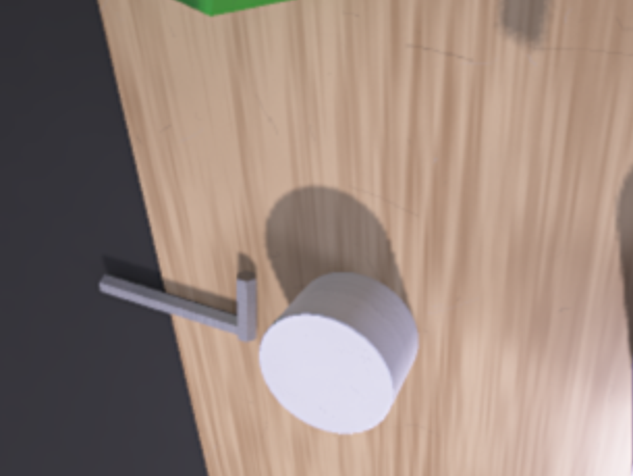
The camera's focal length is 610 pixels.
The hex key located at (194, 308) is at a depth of 23.4cm.
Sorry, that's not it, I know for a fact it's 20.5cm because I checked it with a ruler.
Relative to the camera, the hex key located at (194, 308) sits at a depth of 20.5cm.
